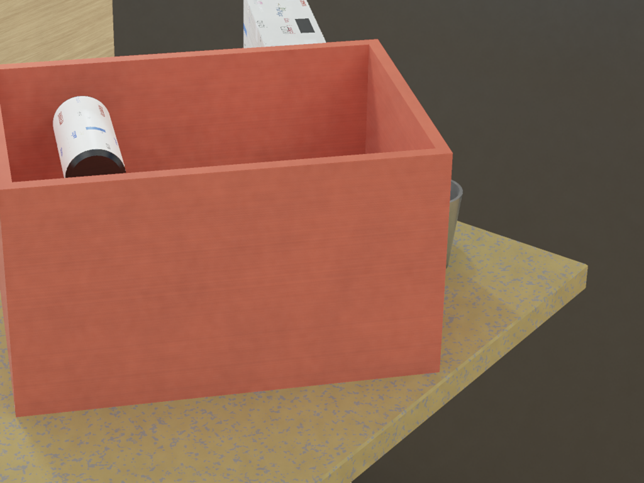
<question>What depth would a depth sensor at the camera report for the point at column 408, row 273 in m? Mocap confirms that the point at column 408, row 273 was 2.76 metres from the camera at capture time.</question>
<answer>Relative to the camera, the point at column 408, row 273 sits at a depth of 2.76 metres.</answer>
